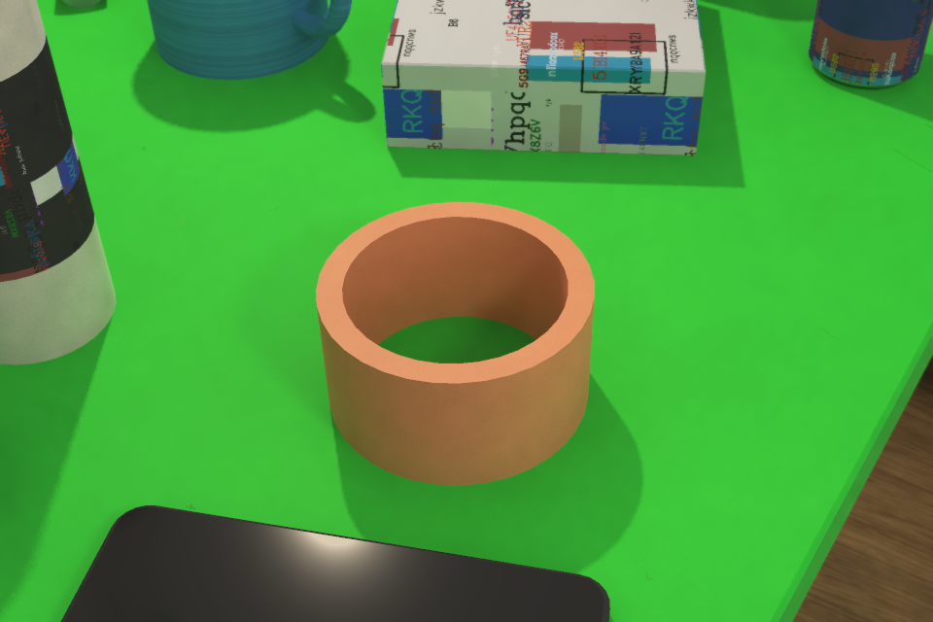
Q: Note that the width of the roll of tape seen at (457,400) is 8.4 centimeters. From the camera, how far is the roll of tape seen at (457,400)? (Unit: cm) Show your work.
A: True size = 8.4 cm (your figure)
Edges: (322, 344), (591, 344)
Size in the image = 591 - 322 = 269 px
Focal length ≈ 1260 px
Depth = focal length × true size / size in the image = 1260 × 8.4 / 269 = 39.3 cm
